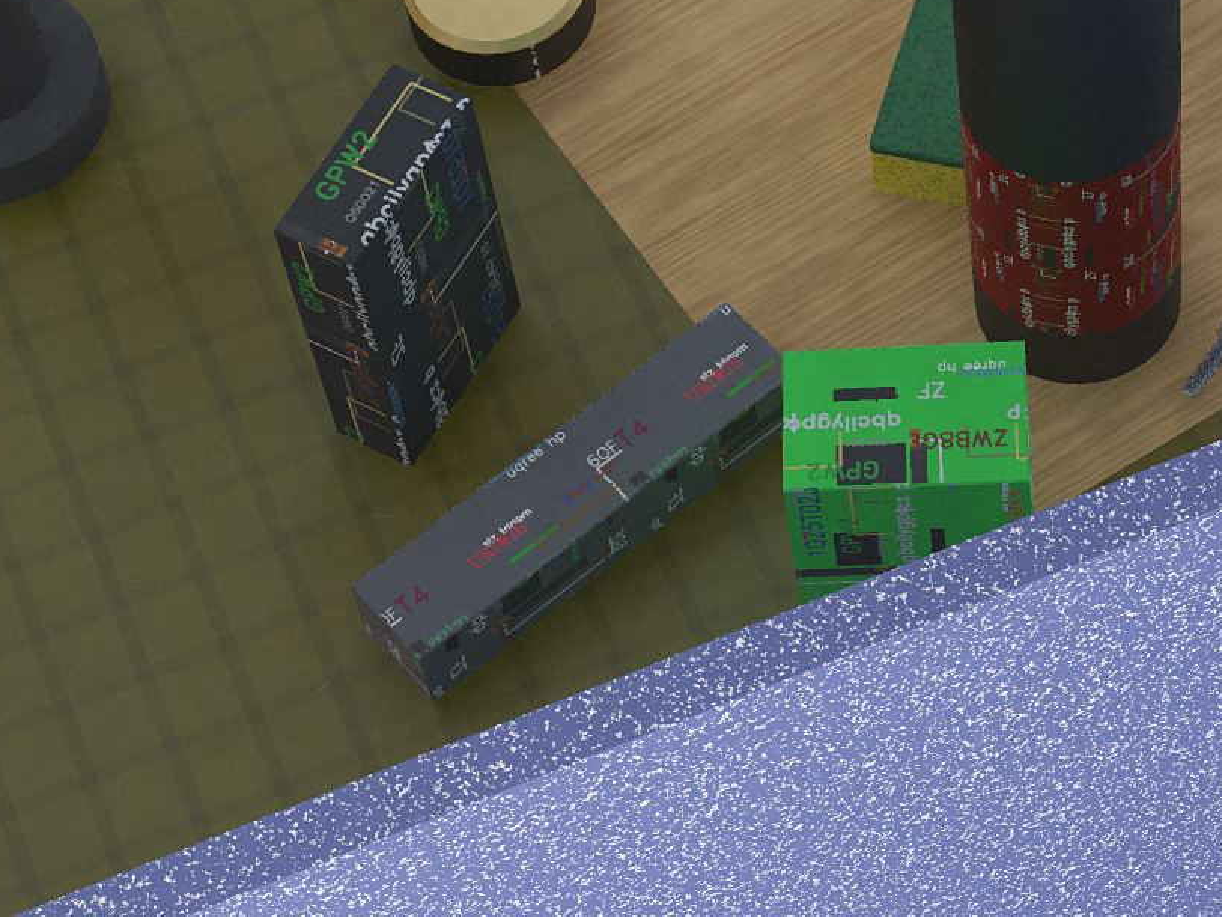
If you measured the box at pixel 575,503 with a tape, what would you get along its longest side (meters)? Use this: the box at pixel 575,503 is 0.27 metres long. 0.27
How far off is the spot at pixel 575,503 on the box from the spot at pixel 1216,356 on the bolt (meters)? 0.36
